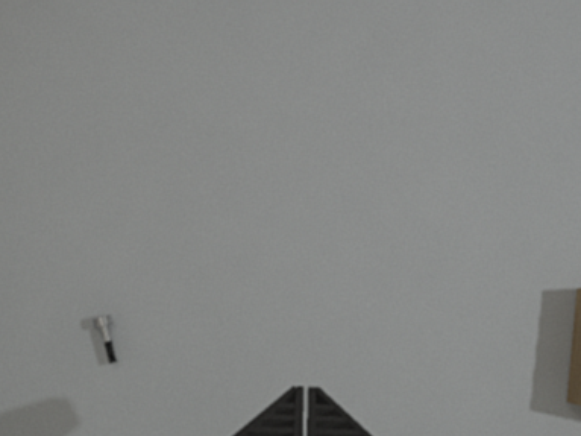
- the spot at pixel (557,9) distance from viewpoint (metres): 0.3
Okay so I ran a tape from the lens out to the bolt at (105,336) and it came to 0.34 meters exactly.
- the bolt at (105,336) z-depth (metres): 0.34
